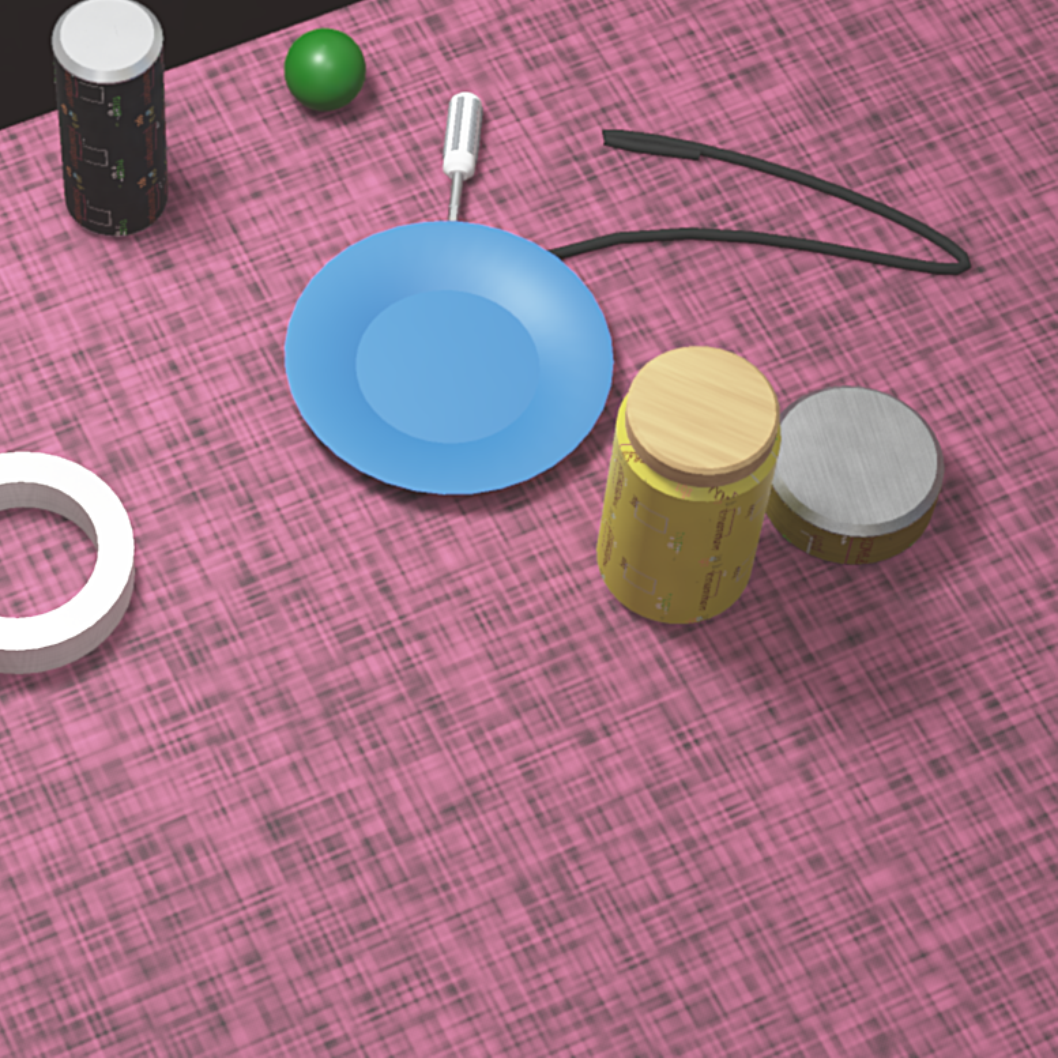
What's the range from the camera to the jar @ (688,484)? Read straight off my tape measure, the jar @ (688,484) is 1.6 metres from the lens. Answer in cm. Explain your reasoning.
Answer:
Depth ≈ 160.0 cm (your figure)
There's nothing to calculate: the depth is 160.0 cm.
